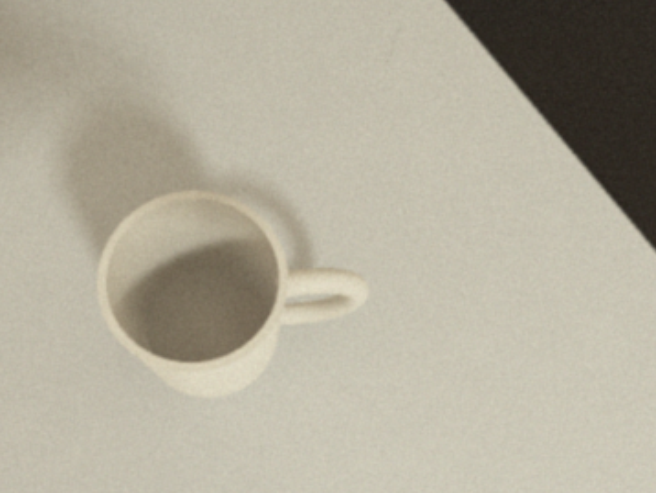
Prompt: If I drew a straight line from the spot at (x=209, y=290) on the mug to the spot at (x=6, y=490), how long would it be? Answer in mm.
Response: The 3D distance between the spot at (x=209, y=290) on the mug and the spot at (x=6, y=490) comes to 127mm.

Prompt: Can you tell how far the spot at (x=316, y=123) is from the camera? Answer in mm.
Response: The spot at (x=316, y=123) is at a depth of 357mm.

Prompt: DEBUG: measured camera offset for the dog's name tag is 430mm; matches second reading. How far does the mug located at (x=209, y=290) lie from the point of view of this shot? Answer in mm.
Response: The z-distance from the camera to the mug located at (x=209, y=290) is 316mm.

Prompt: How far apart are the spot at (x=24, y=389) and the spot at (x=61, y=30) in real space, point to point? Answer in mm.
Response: The 3D distance between the spot at (x=24, y=389) and the spot at (x=61, y=30) comes to 197mm.

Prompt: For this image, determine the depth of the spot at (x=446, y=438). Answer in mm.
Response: The z-distance from the camera to the spot at (x=446, y=438) is 310mm.

